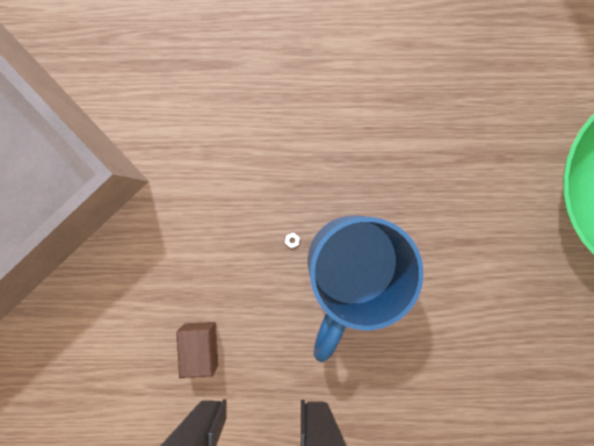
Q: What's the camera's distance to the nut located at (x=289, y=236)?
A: 430 millimeters
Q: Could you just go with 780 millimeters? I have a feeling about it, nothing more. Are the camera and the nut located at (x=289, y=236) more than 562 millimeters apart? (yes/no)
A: no
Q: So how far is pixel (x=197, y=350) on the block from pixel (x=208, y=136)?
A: 167 millimeters
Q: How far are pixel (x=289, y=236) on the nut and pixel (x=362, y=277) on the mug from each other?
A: 67 millimeters
